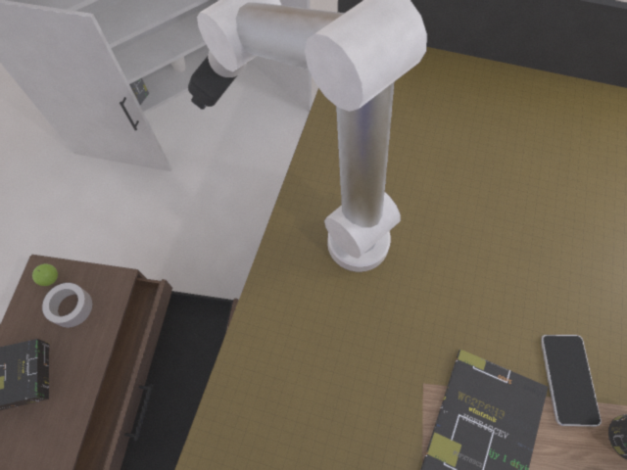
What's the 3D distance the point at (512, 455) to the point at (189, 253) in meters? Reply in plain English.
Somewhere around 1.36 metres.
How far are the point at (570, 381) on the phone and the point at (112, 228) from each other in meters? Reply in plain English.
Around 1.657 metres, point to point.
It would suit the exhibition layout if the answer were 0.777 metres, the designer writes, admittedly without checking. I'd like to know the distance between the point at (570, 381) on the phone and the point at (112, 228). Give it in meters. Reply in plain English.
They're about 1.657 metres apart.
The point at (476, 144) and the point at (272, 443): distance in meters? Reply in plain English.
Somewhere around 0.747 metres.
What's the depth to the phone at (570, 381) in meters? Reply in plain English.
Estimated at 0.833 metres.
